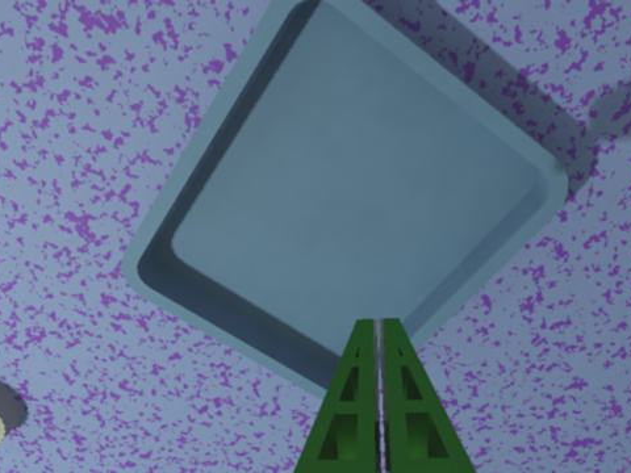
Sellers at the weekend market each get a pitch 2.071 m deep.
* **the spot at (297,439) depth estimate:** 0.31 m
